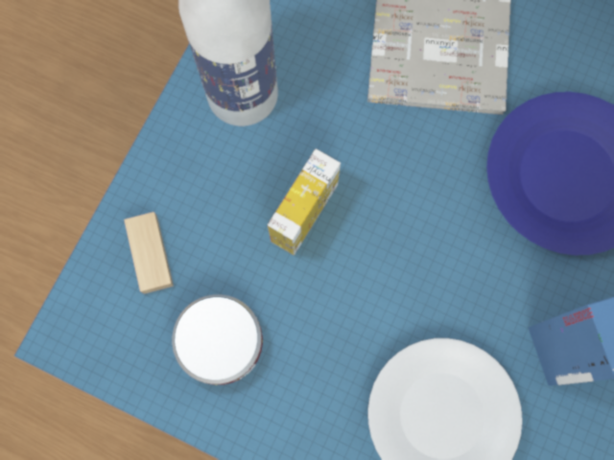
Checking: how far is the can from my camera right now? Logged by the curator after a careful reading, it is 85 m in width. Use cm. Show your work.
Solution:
85 m can't be right, so I'll go by the picture.
Actual size: about 8.5 cm
Opposite edges: (173, 339), (262, 339)
Apparent size = 262 - 173 = 89 px
Focal length: about 770 px
Depth = focal length * actual size / apparent size = 770 * 8.5 / 89 = 73.5 cm
